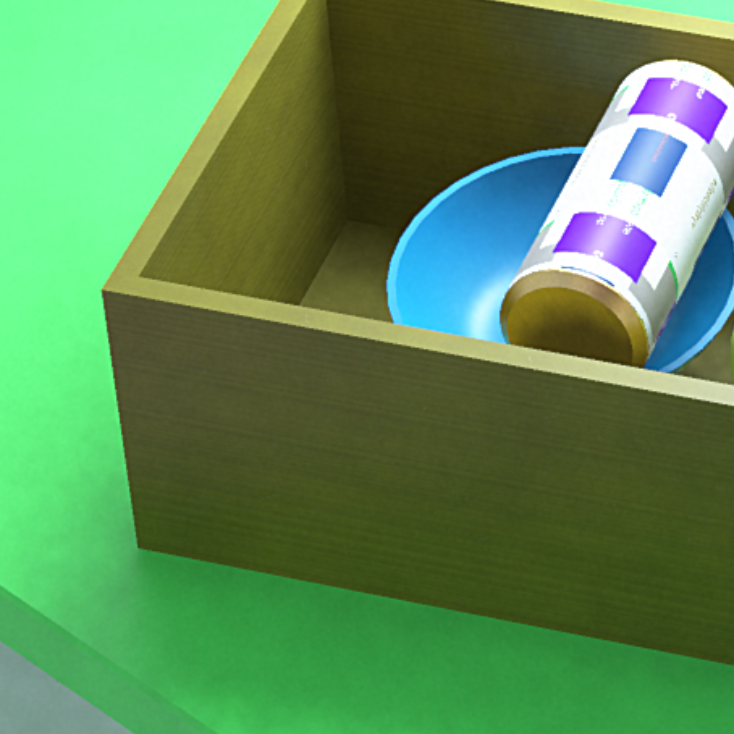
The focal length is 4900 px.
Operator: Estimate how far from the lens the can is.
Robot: Estimated at 1.67 m.
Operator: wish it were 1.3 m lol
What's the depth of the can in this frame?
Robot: Approximately 1.67 m.
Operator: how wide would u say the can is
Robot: roughly 0.05 m
